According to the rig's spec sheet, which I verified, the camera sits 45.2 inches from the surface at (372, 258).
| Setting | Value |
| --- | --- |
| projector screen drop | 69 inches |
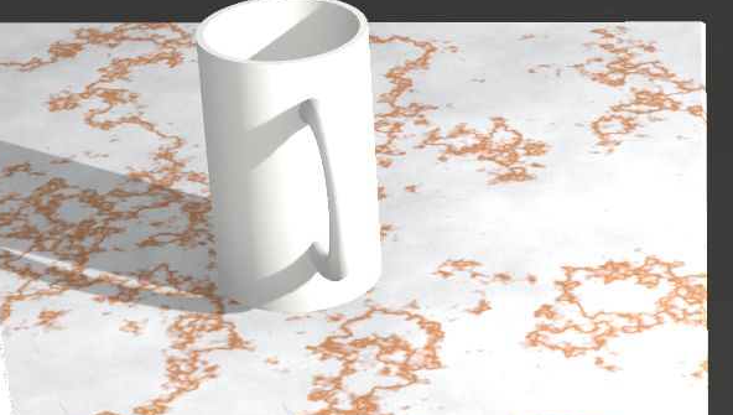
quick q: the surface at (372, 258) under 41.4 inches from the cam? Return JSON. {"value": false}
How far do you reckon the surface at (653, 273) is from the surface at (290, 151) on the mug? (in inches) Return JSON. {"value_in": 7.3}
